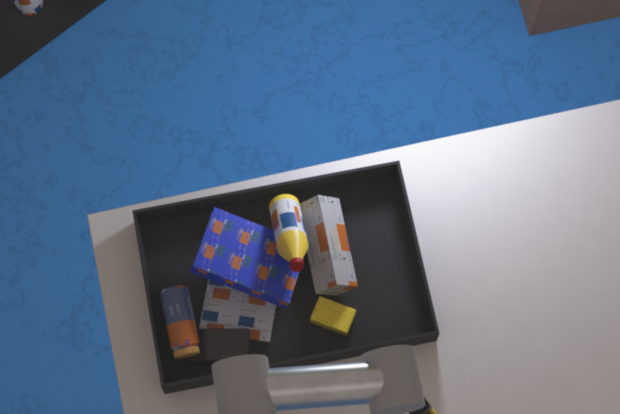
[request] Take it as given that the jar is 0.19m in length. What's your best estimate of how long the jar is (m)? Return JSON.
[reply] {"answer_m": 0.19}
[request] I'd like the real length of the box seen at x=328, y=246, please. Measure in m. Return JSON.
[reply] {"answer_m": 0.27}
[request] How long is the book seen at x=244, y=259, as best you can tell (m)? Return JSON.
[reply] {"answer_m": 0.27}
